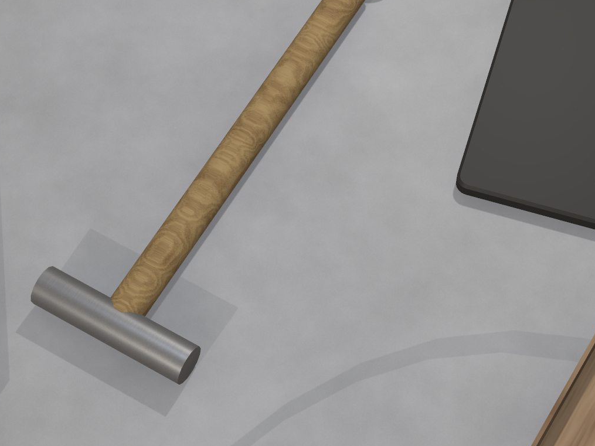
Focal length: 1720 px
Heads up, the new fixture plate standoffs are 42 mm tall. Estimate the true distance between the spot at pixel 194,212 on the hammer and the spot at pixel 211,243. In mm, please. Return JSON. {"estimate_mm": 29}
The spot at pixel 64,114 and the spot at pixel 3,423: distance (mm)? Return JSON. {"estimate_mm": 225}
